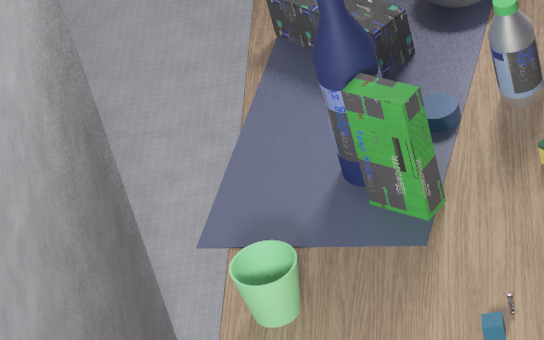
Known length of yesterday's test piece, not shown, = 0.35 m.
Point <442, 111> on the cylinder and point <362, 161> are 0.17 m apart.
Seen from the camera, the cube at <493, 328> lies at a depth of 2.47 m.
